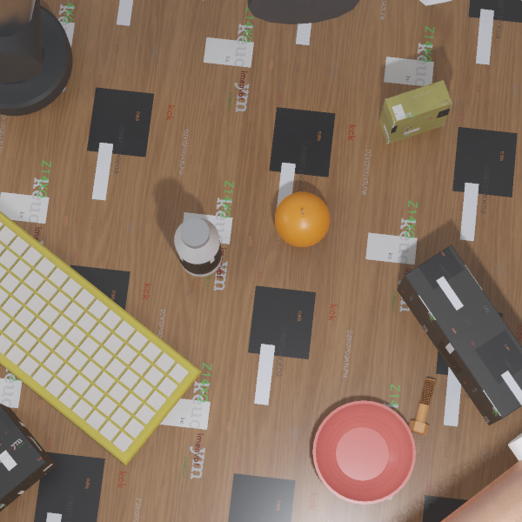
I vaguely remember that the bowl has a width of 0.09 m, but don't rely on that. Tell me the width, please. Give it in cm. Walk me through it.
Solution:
Depth ~ 150.6 cm
Endpoints: (327, 416), (400, 489)
Span in the image = sqrt((400 - 327)**2 + (489 - 416)**2) = 103 px
Focal length ~ 1410 px
Actual span = depth * span in the image / focal length = 150.6 * 103 / 1410 = 11.0 cm
